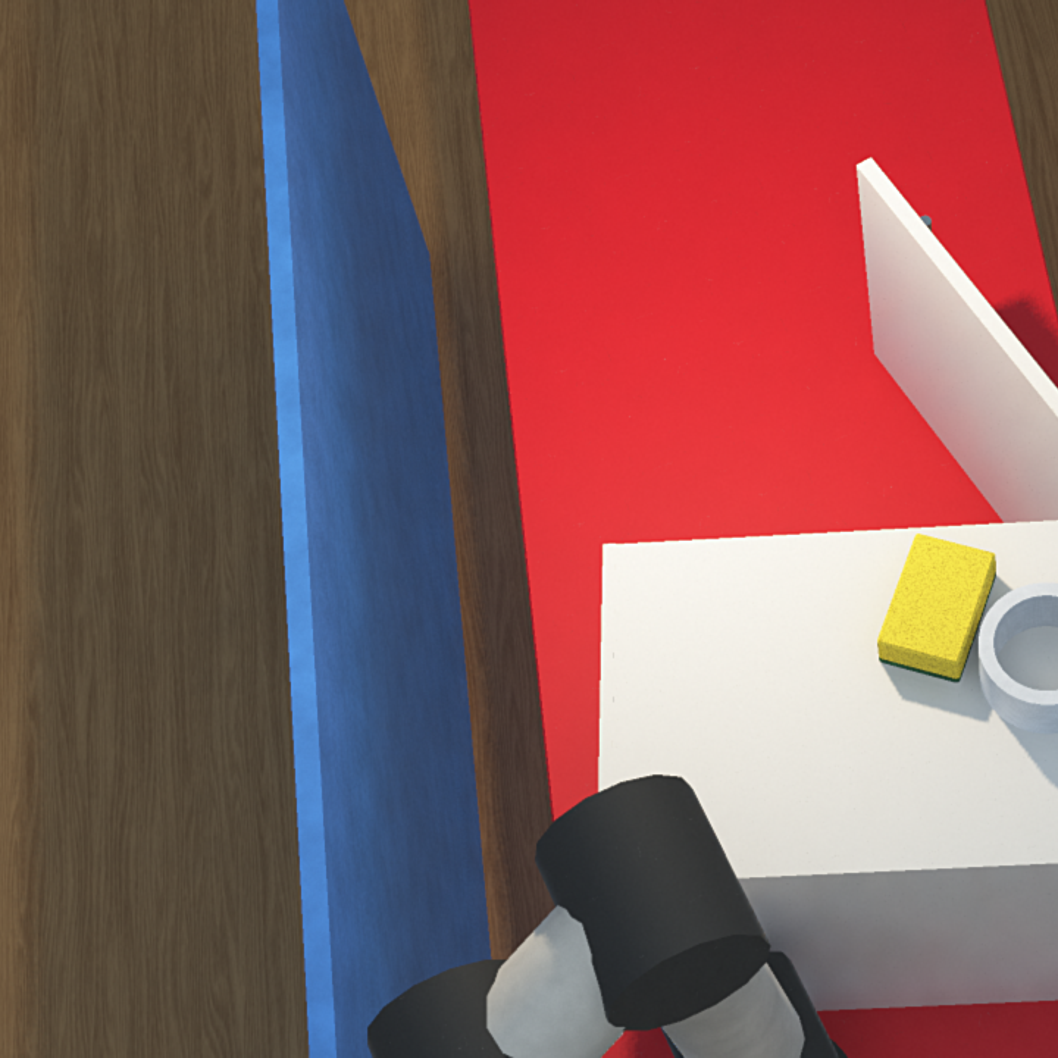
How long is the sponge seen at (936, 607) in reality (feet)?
close to 0.3 ft
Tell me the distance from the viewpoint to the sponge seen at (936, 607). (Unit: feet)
6.3 ft.
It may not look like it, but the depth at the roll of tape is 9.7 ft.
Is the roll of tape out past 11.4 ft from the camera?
No
